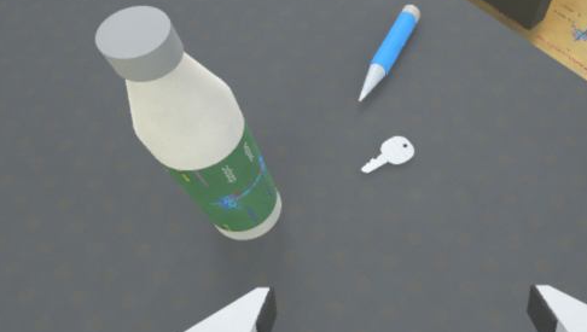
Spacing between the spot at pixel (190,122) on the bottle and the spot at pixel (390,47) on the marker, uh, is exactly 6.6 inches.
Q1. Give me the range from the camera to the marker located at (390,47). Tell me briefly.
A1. 11.1 inches.

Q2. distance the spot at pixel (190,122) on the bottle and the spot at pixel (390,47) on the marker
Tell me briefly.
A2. Straight line: 6.6 inches.

